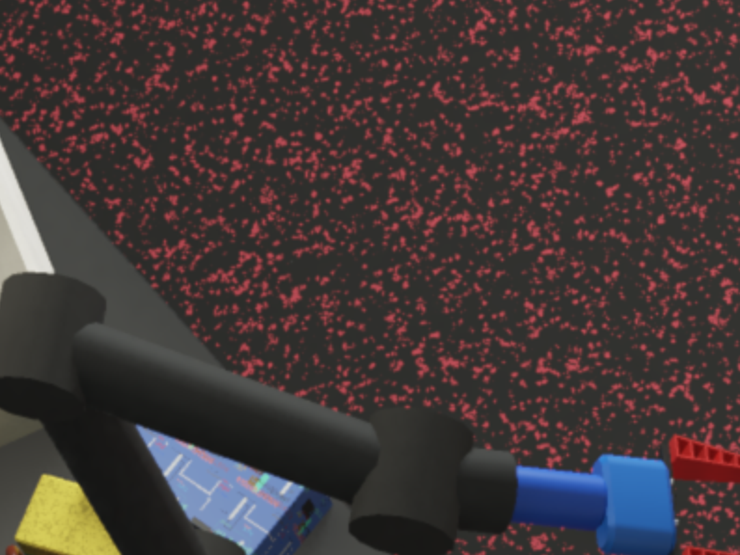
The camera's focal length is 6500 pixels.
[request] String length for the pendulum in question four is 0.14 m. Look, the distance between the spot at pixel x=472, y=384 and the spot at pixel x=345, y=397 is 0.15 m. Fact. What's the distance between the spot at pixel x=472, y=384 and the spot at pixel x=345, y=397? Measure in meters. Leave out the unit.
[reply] 0.15
